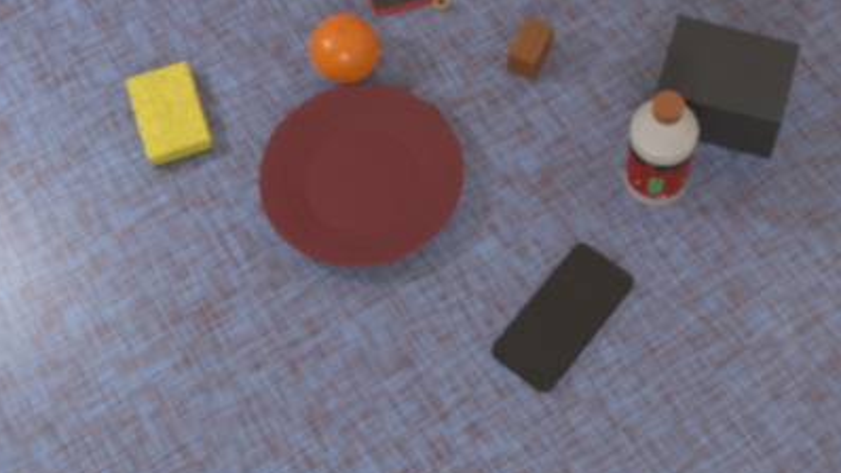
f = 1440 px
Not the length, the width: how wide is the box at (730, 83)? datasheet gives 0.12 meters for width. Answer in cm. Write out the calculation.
Physical size ≈ 12.0 cm (as stated)
So the width is 12.0 cm.
